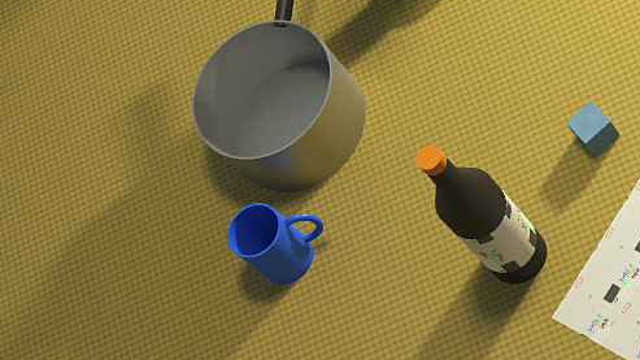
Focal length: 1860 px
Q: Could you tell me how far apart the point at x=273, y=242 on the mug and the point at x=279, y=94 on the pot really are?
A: 0.28 metres
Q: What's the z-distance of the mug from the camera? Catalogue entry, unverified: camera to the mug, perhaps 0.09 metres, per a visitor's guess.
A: 2.33 metres
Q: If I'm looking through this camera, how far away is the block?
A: 2.3 metres
